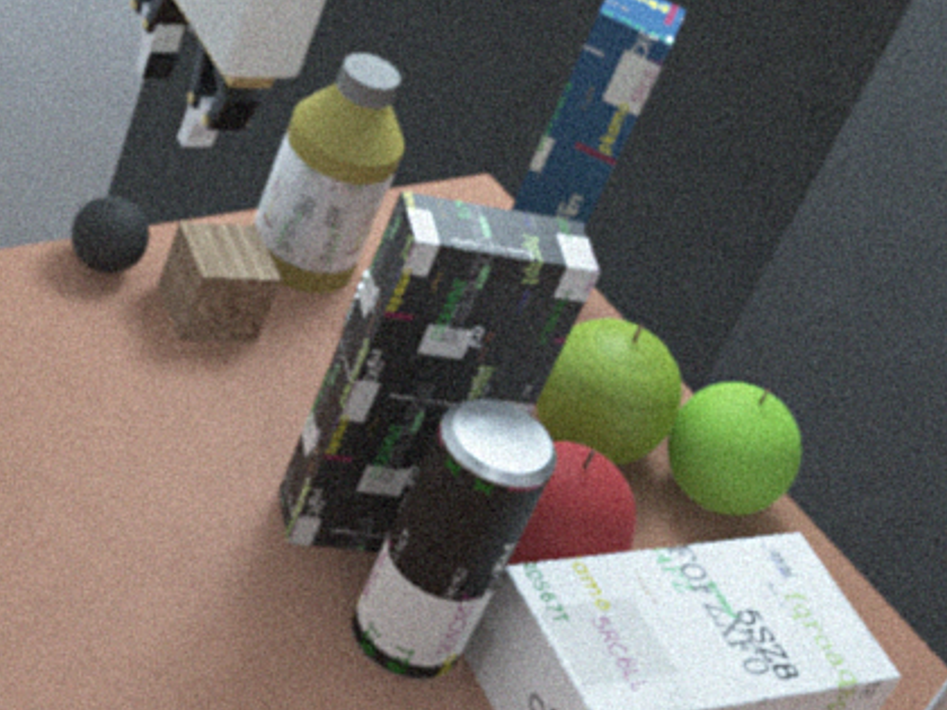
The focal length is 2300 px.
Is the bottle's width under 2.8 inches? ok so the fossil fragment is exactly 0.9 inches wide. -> Yes.
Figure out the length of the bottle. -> 5.2 inches.
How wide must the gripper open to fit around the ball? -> 1.5 inches.
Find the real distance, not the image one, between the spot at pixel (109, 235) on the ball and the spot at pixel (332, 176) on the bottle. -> 4.7 inches.
